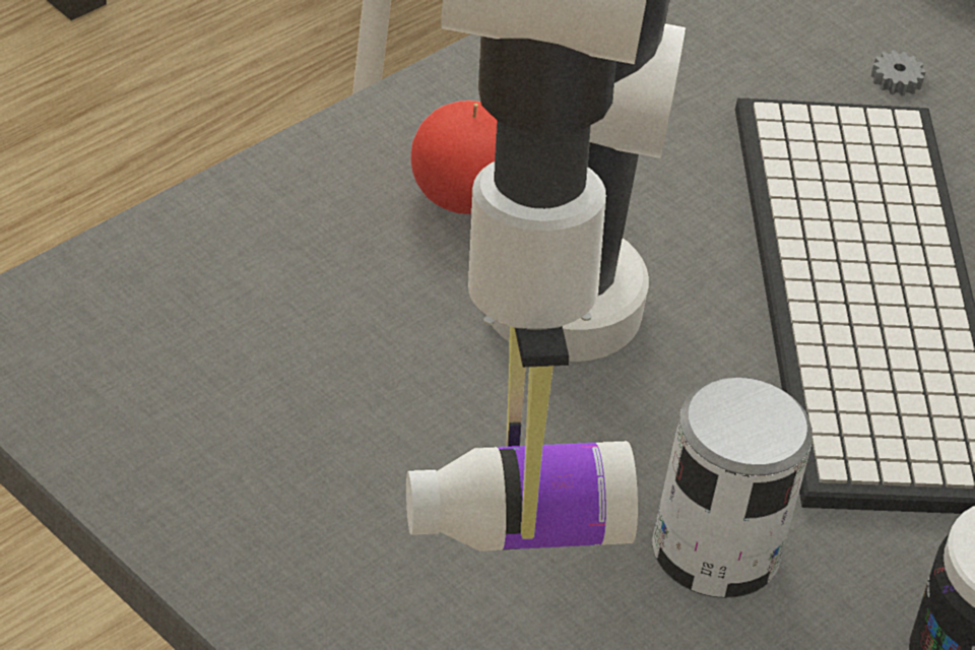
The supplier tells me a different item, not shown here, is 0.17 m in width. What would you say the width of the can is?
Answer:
0.07 m
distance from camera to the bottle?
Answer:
1.48 m
